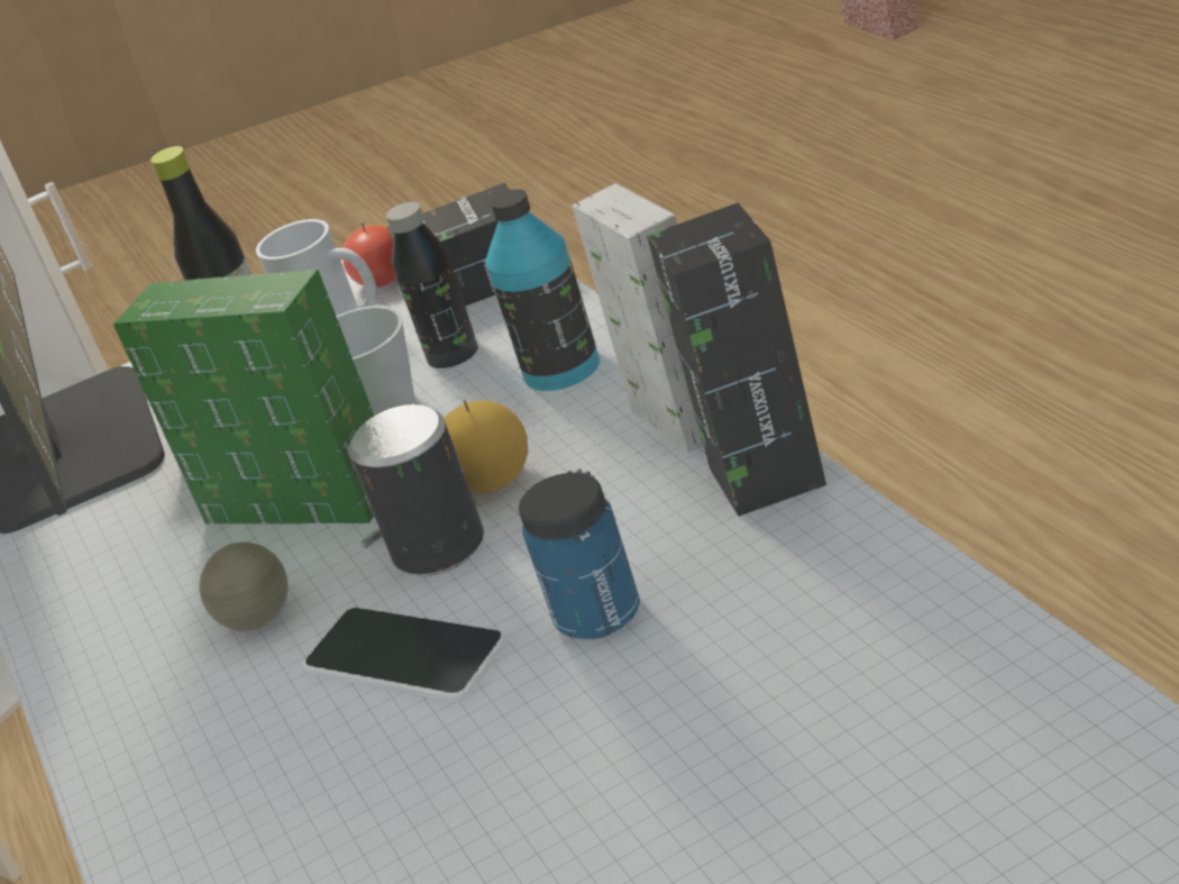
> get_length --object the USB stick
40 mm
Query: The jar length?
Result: Approximately 113 mm
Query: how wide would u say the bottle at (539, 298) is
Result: Approximately 65 mm
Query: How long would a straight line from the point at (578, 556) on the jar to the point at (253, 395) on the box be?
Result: Approximately 331 mm
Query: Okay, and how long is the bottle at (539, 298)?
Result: Approximately 174 mm
